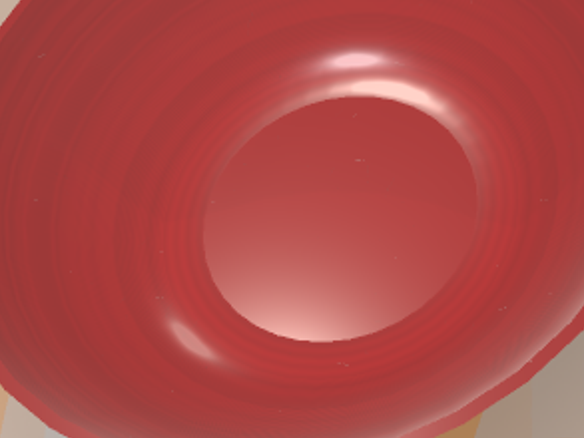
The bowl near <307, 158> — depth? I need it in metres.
approximately 0.332 m
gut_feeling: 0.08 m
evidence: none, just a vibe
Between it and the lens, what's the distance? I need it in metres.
approximately 0.332 m
